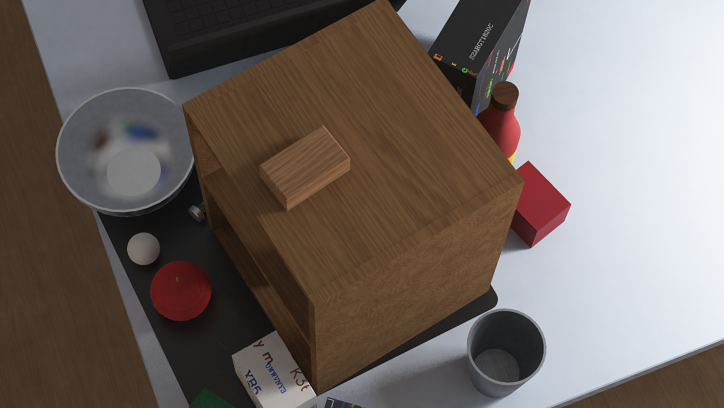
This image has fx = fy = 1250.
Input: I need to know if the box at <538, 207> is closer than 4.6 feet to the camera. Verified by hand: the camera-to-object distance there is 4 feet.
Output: Yes.
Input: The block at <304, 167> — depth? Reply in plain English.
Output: The depth is 3.2 feet.
